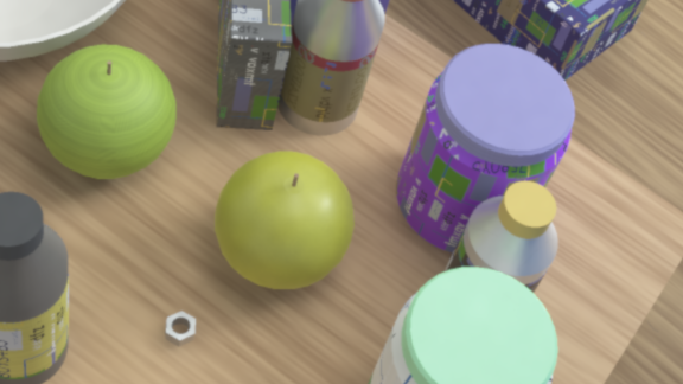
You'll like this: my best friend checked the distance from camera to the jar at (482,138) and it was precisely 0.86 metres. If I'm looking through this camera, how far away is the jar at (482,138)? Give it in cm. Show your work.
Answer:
Depth = 86.0 cm (from the question)
So the depth is 86.0 cm.
